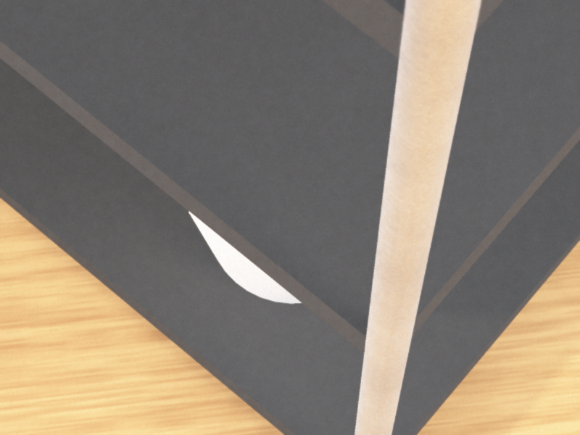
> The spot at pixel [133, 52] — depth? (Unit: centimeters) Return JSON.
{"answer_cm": 46}
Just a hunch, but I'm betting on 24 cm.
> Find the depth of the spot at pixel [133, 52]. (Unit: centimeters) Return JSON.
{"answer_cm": 46}
